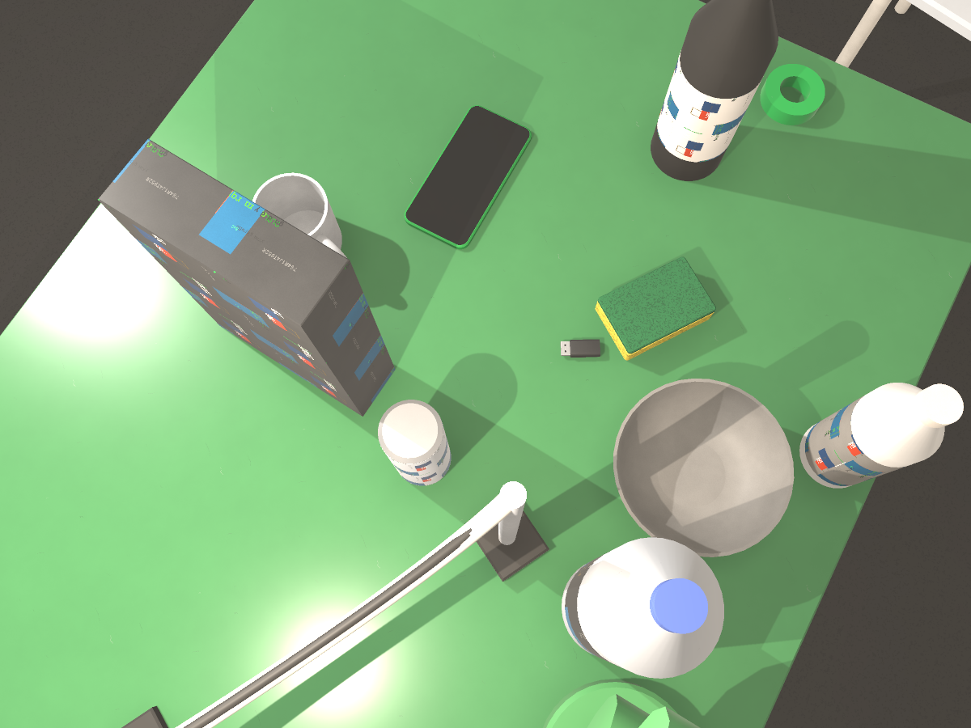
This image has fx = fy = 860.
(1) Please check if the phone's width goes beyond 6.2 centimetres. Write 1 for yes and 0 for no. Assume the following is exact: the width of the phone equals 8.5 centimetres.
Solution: 1
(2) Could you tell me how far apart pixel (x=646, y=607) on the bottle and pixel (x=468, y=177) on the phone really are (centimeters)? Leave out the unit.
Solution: 59.5
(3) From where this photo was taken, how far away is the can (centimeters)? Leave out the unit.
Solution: 77.5
